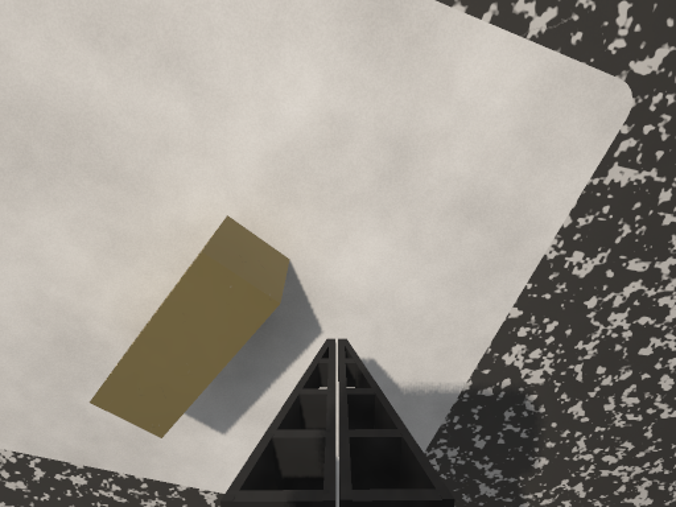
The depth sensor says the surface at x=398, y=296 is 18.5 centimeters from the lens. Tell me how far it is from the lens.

18.5 centimeters

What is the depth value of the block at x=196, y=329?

14.6 centimeters

